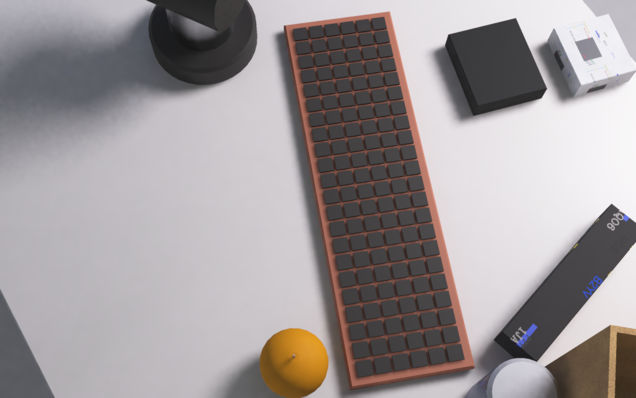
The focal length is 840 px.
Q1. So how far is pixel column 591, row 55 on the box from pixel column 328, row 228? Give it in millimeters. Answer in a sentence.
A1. The Euclidean distance from pixel column 591, row 55 on the box to pixel column 328, row 228 measures 374 millimetres.

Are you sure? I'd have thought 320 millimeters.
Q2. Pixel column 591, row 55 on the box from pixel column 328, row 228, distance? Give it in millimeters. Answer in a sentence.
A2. Pixel column 591, row 55 on the box and pixel column 328, row 228 are 374 millimetres apart.

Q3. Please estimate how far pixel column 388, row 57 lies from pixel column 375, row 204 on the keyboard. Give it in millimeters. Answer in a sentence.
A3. Measured in 3D, the distance from pixel column 375, row 204 on the keyboard to pixel column 388, row 57 is 187 millimetres.

